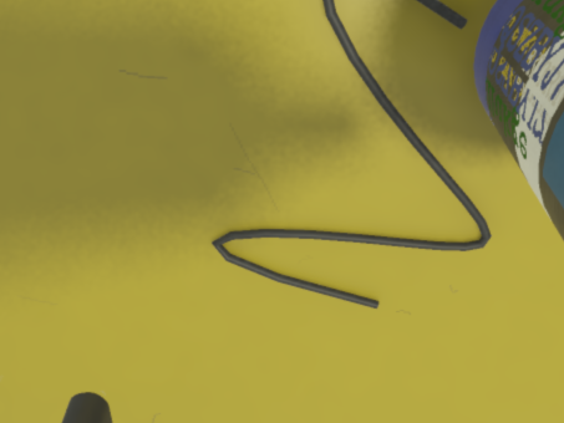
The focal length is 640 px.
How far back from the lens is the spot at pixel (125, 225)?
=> 22.9 centimeters
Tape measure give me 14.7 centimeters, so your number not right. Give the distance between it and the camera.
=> 14.7 centimeters
